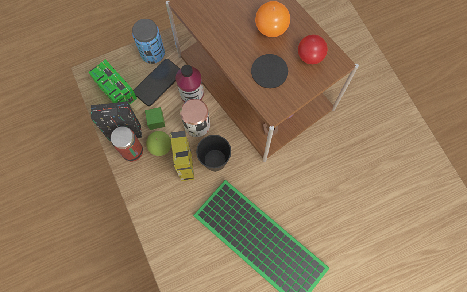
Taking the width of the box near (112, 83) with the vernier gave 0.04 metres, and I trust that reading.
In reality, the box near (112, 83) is 0.04 metres wide.
